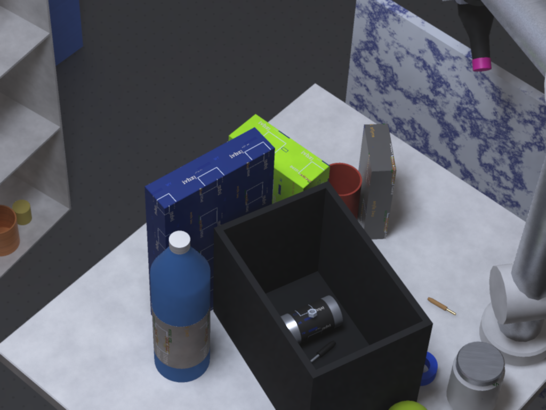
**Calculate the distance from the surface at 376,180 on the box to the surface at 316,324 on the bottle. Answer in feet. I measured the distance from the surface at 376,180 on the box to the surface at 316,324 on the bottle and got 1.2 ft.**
1.2 ft

